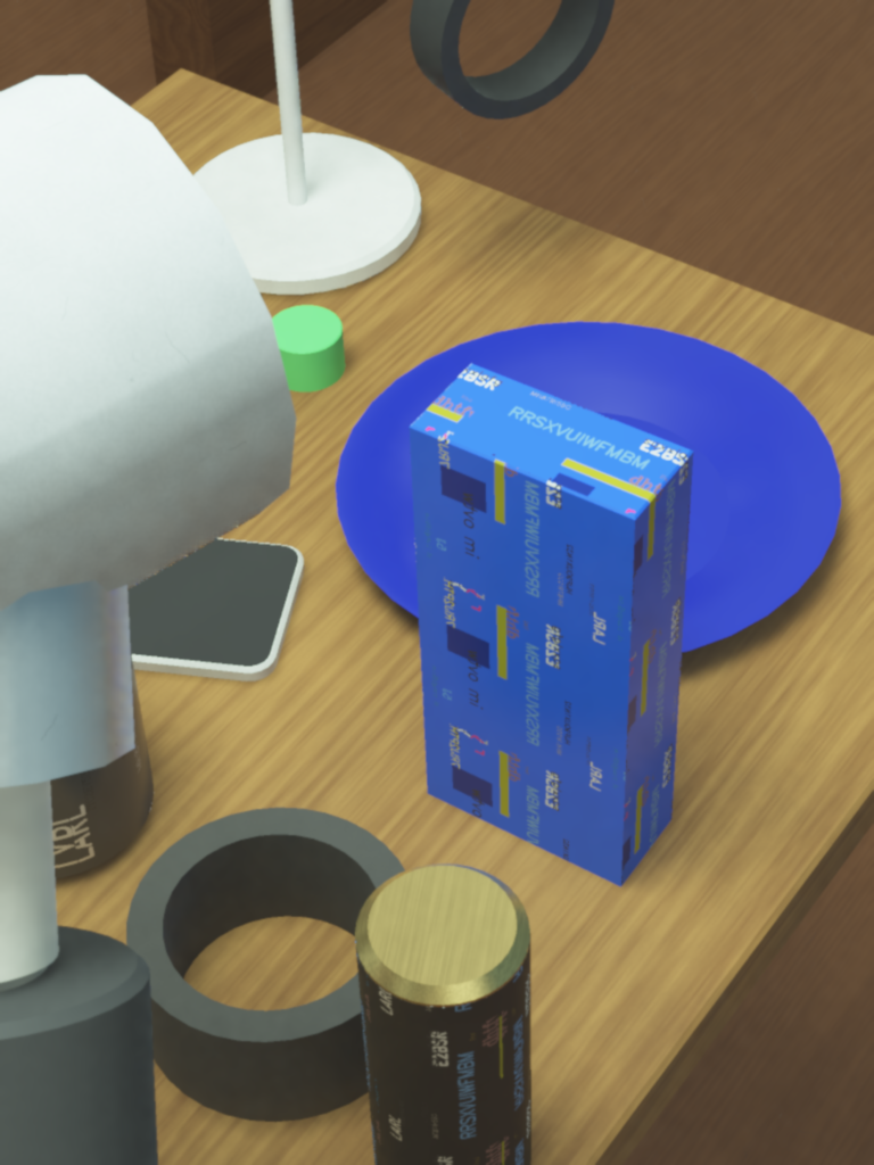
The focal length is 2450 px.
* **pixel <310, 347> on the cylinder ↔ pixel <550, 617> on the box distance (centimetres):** 31
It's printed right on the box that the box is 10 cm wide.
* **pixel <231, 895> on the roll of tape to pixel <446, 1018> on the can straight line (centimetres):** 19
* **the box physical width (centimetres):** 10
